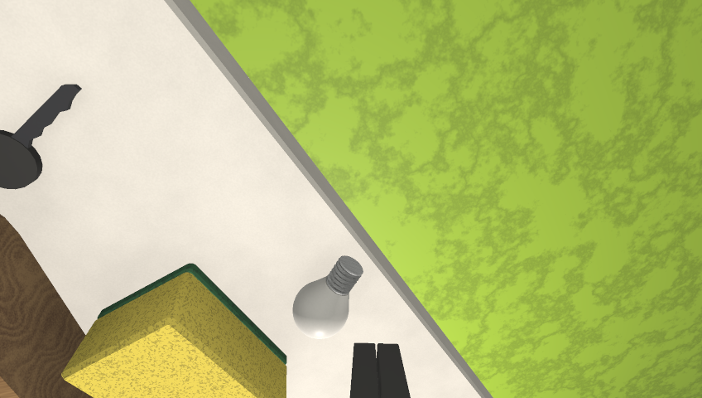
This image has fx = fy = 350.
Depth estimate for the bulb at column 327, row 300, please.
16.8 centimeters
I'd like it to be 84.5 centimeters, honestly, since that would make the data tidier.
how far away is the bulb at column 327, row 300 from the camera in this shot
16.8 centimeters
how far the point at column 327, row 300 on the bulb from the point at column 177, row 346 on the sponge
6.6 centimeters
